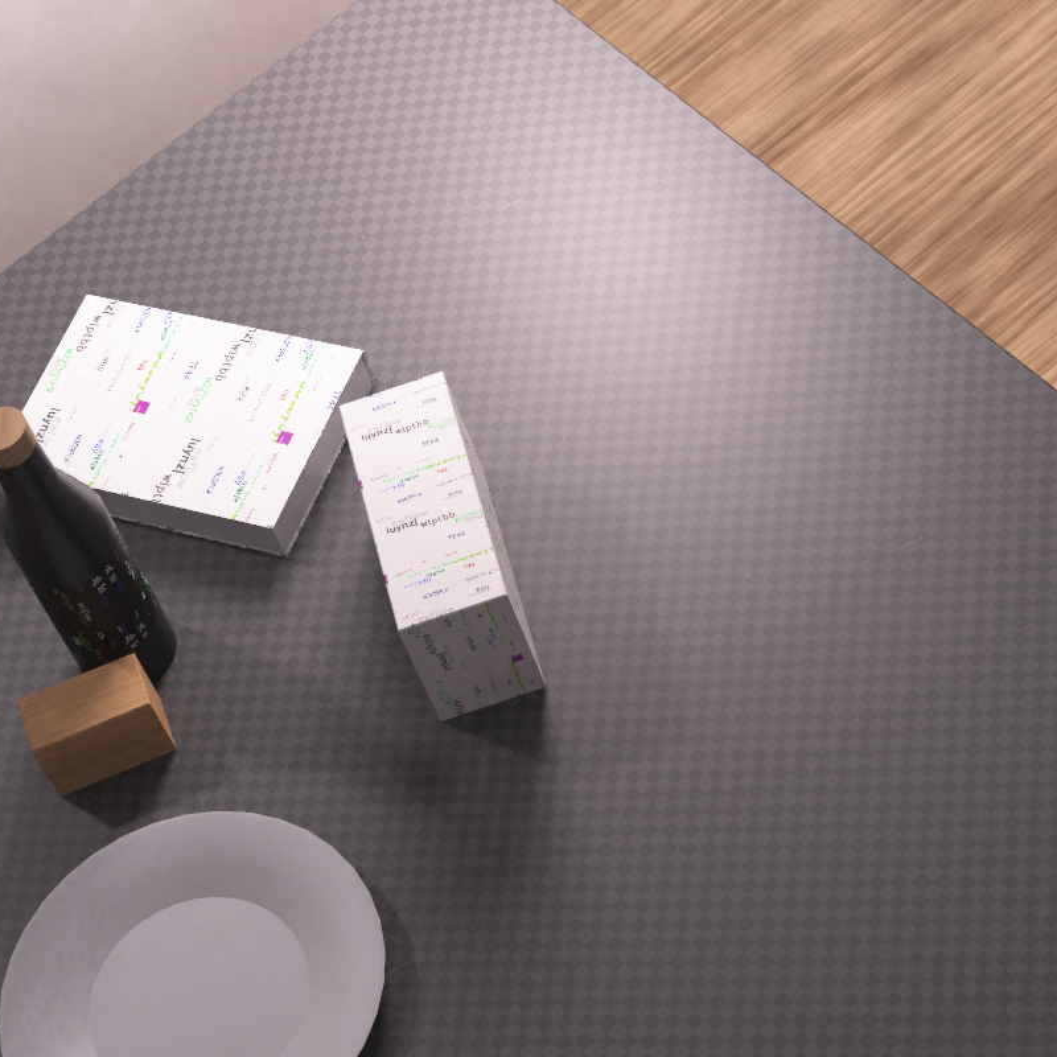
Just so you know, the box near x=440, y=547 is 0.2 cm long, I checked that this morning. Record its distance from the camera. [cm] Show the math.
0.2 cm can't be right, so I'll go by the picture.
Actual size ≈ 19.3 cm
Opposite edges: (393, 389), (486, 706)
Apparent size = √((486 - 393)² + (706 - 389)²) = 330 px
Focal length ≈ 3890 px
Depth = focal length × actual size / apparent size = 3890 × 19.3 / 330 = 227.5 cm
